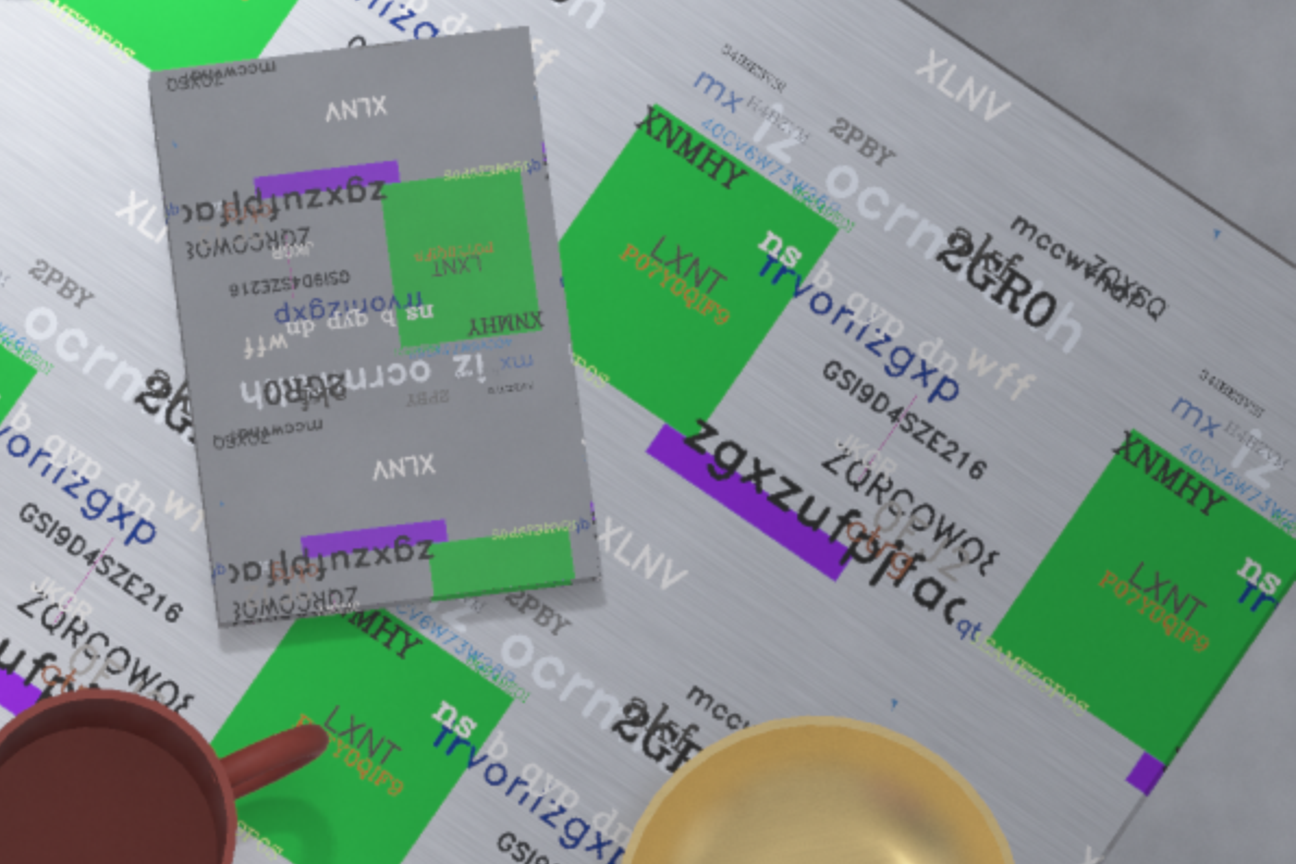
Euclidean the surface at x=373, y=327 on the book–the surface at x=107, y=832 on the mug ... 0.6 ft
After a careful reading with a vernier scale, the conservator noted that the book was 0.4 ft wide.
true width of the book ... 0.4 ft
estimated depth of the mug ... 9.5 ft
